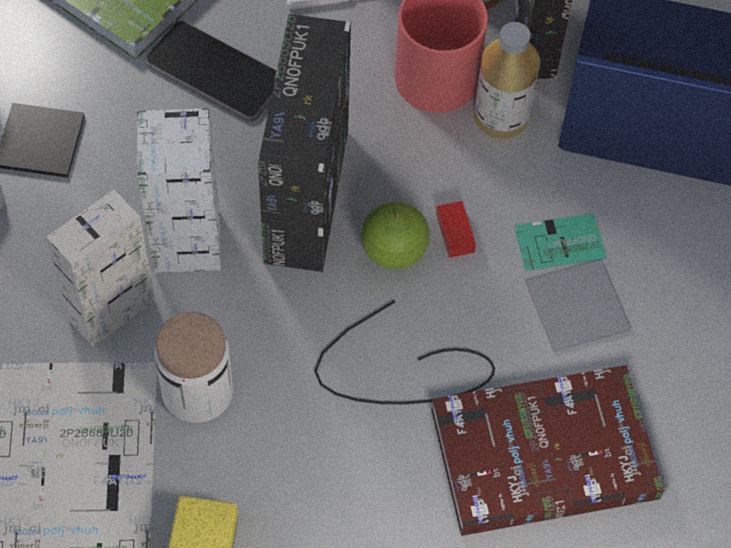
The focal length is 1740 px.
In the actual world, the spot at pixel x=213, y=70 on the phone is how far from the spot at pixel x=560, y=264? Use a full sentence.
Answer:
The straight-line distance between the spot at pixel x=213, y=70 on the phone and the spot at pixel x=560, y=264 is 0.43 metres.
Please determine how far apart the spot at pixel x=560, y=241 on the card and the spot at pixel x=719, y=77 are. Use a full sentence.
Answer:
The vector from the spot at pixel x=560, y=241 on the card to the spot at pixel x=719, y=77 has a length of 0.27 metres.
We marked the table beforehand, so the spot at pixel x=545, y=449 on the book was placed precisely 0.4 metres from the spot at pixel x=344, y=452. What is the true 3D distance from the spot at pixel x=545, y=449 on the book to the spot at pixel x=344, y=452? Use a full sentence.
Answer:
The Euclidean distance from the spot at pixel x=545, y=449 on the book to the spot at pixel x=344, y=452 measures 0.4 metres.
